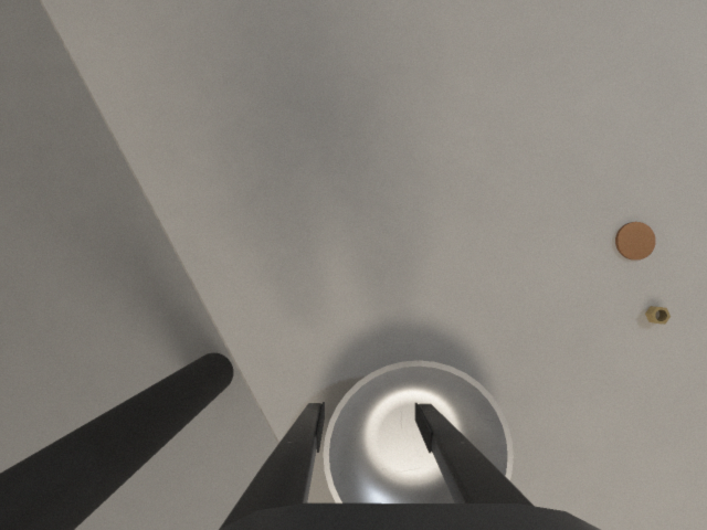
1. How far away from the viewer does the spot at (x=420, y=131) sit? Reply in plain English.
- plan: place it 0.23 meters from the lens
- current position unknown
Measured from the camera, the spot at (x=420, y=131) is 0.214 meters away.
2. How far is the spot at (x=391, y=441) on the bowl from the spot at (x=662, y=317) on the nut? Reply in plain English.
Taking depth into account, the spot at (x=391, y=441) on the bowl and the spot at (x=662, y=317) on the nut are 0.173 meters apart.
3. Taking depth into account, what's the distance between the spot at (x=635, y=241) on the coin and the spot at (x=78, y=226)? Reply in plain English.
Straight-line distance, the spot at (x=635, y=241) on the coin to the spot at (x=78, y=226): 1.002 meters.
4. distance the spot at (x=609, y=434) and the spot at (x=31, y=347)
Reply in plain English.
The direct distance between the spot at (x=609, y=434) and the spot at (x=31, y=347) works out to 1.075 meters.
